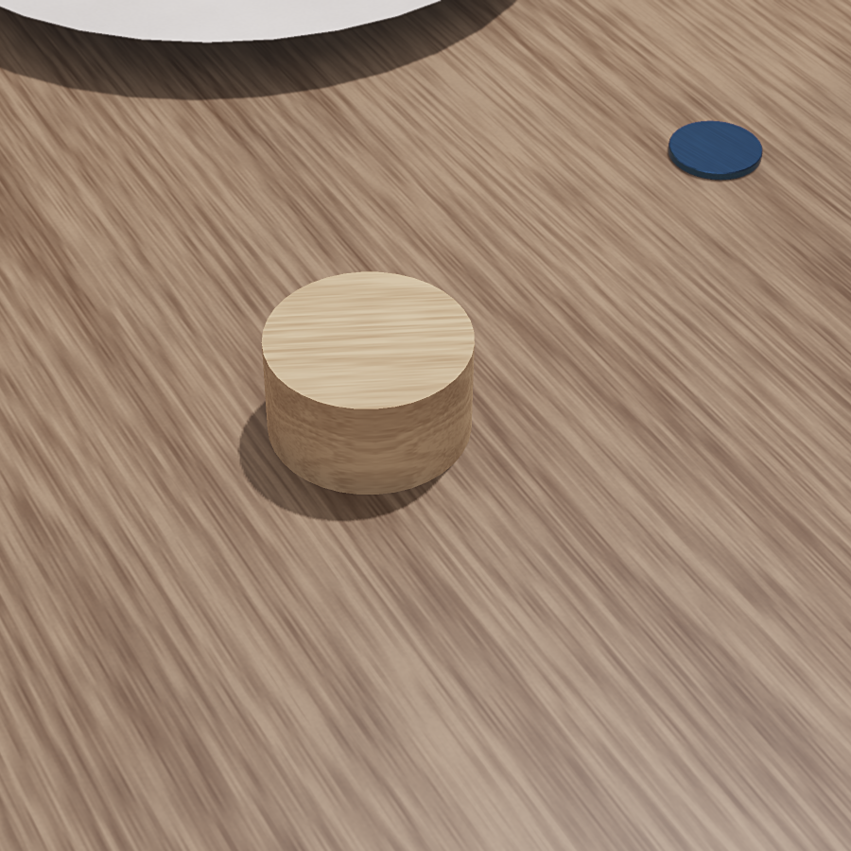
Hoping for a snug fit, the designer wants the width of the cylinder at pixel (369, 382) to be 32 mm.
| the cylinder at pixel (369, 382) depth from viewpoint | 324 mm |
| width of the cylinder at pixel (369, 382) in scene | 37 mm |
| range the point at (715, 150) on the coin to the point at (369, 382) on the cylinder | 127 mm |
